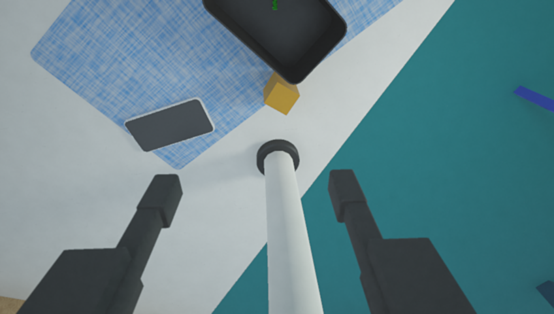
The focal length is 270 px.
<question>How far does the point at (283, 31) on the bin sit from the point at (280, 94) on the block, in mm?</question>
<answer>101 mm</answer>
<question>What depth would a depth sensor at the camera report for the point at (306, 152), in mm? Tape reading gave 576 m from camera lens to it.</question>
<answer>Roughly 576 mm. The 576 m figure must have the wrong number or unit.</answer>
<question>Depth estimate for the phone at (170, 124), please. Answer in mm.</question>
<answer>508 mm</answer>
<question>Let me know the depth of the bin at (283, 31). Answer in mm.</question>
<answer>436 mm</answer>
